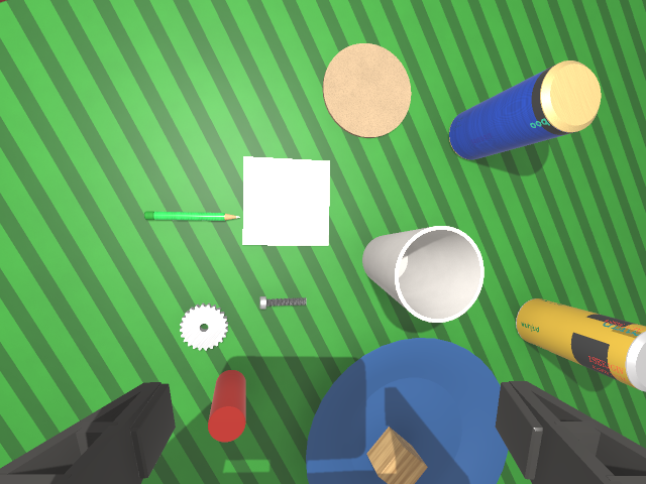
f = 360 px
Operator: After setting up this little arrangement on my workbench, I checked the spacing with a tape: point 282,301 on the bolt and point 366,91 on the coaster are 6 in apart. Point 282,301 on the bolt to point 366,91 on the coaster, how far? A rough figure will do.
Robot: 6 in
